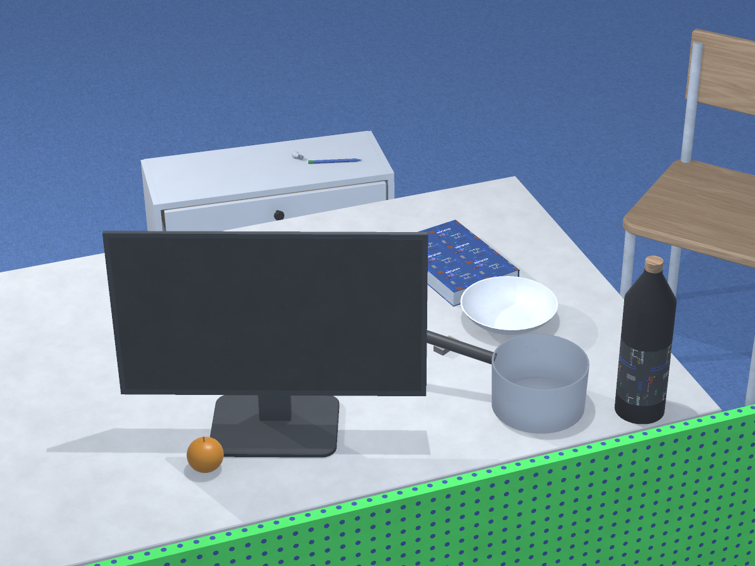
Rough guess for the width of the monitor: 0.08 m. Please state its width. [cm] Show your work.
Depth ≈ 275.6 cm
Edge pixels: (115, 343), (426, 345)
Apparent size = √((426 - 115)² + (345 - 343)²) = 311 px
Focal length ≈ 1640 px
Physical size = depth · apparent size / focal length = 275.6 · 311 / 1640 = 52.3 cm
